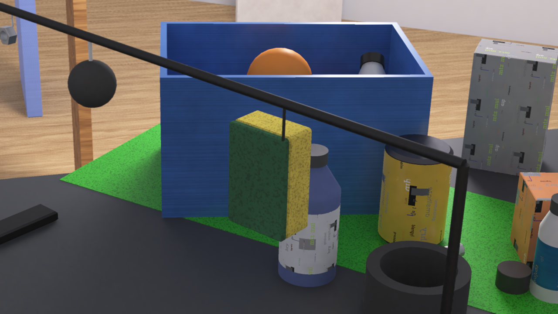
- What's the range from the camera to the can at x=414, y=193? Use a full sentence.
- The depth of the can at x=414, y=193 is 108.2 centimeters.
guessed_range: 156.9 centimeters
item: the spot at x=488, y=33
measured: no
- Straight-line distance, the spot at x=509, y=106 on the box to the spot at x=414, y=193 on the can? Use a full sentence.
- The Euclidean distance from the spot at x=509, y=106 on the box to the spot at x=414, y=193 on the can measures 25.4 centimeters.
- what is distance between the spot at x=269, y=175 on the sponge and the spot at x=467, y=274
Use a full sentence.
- A string stretched from the spot at x=269, y=175 on the sponge to the spot at x=467, y=274 would measure 28.5 centimeters.
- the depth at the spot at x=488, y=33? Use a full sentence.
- The depth of the spot at x=488, y=33 is 438 centimeters.
